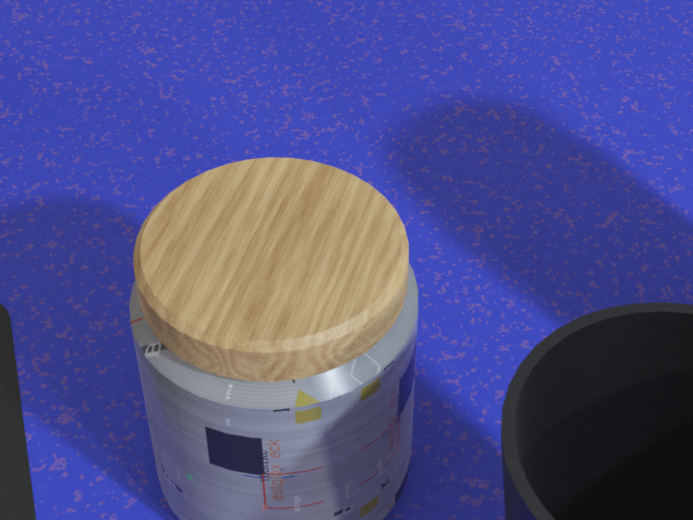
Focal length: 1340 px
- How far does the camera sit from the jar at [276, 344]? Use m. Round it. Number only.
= 0.32
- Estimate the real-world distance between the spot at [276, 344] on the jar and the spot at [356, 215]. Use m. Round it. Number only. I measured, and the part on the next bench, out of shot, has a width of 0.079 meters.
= 0.05
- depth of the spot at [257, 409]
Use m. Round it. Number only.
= 0.33
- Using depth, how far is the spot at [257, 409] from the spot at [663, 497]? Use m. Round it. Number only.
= 0.11
